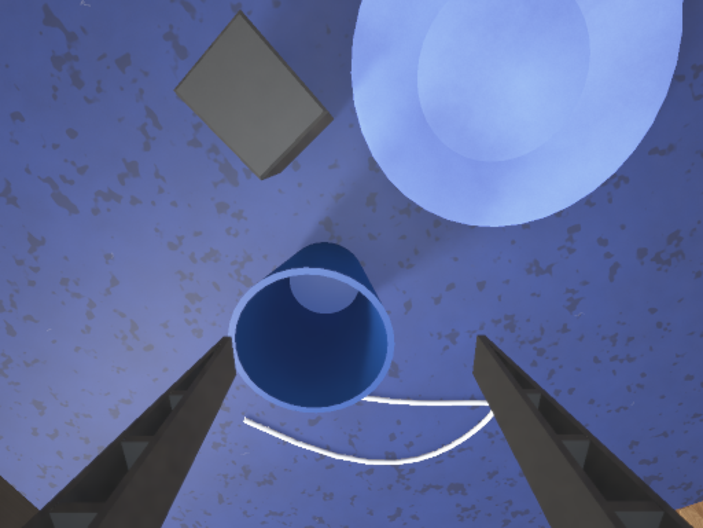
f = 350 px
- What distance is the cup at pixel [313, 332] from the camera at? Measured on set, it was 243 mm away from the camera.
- 243 mm
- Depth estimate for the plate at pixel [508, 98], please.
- approx. 215 mm
